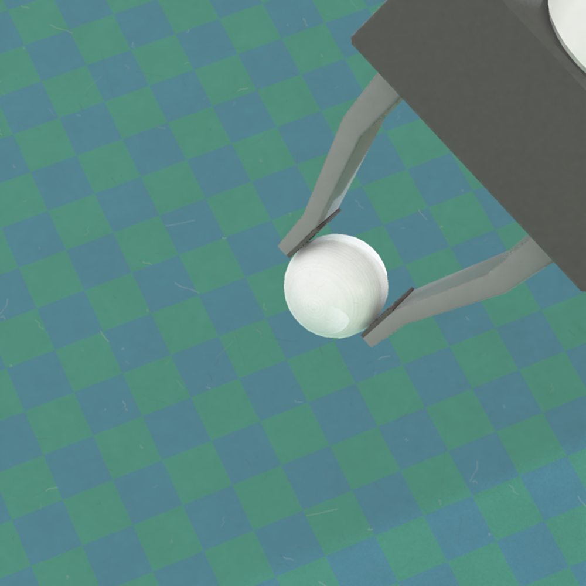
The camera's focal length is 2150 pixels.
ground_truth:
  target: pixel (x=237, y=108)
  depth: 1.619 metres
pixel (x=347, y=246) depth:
0.66 metres
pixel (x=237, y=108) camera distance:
1.619 metres
